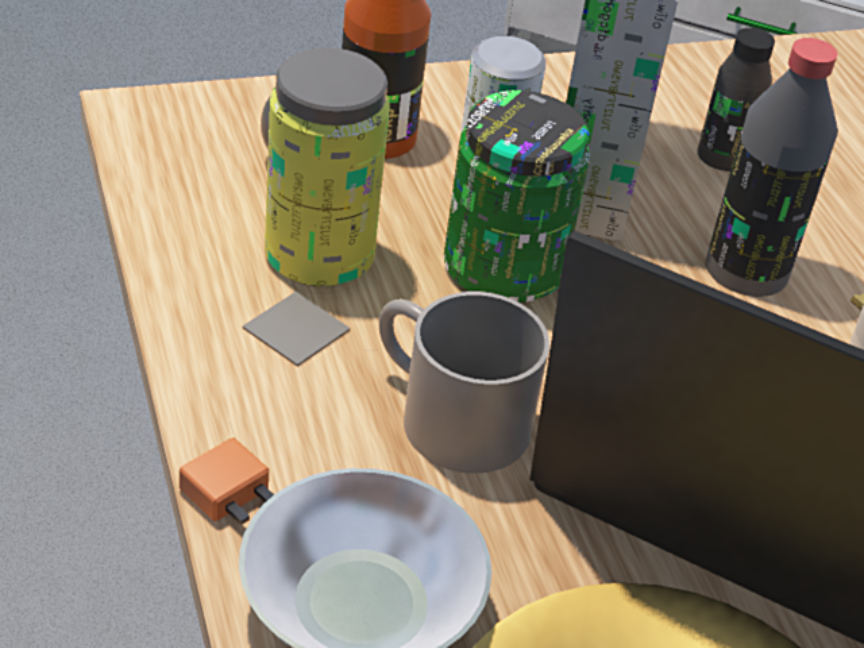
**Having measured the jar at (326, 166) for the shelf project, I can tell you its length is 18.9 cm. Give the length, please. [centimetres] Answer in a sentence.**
The true length of the jar at (326, 166), not its pixel size, is 18.9 cm.

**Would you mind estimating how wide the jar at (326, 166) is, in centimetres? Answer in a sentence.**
For the jar at (326, 166), the width is 8.9 cm.

